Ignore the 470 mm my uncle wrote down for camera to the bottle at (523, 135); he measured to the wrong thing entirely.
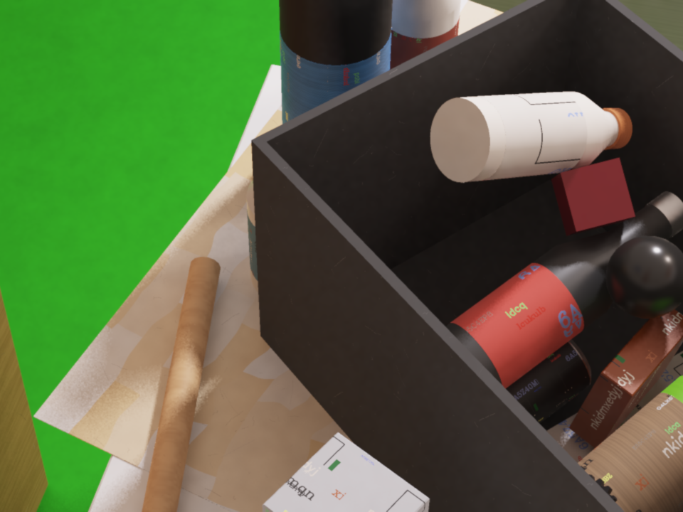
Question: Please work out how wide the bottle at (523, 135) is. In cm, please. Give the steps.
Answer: Distance ≈ 108.9 cm
Opposite edges: (529, 94), (533, 175)
Apparent size = √((533 − 529)² + (175 − 94)²) = 81 px
Focal length ≈ 1590 px
True size = distance × apparent size ÷ focal length = 108.9 × 81 ÷ 1590 = 5.5 cm
